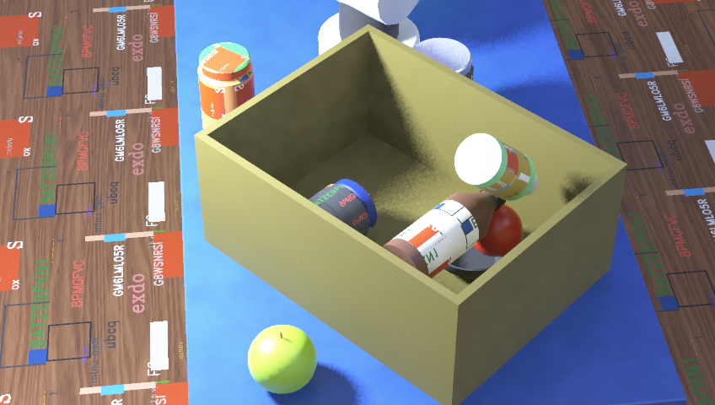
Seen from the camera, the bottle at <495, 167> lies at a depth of 5.2 ft.
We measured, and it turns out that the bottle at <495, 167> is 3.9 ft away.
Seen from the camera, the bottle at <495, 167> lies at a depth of 3.9 ft.
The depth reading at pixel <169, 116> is 7.4 ft.
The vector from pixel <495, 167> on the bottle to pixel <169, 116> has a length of 3.8 ft.
